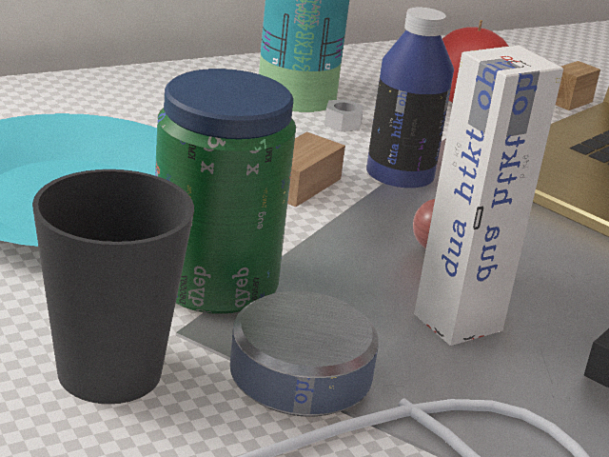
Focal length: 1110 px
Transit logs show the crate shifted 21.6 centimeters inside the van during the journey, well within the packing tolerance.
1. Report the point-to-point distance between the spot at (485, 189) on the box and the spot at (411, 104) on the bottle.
22.5 centimeters
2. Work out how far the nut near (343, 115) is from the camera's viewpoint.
98 centimeters
